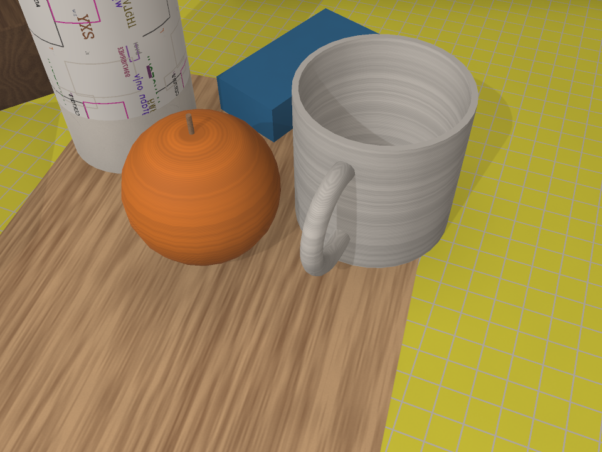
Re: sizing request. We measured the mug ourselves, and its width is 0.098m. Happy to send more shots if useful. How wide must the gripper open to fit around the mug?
0.098m.
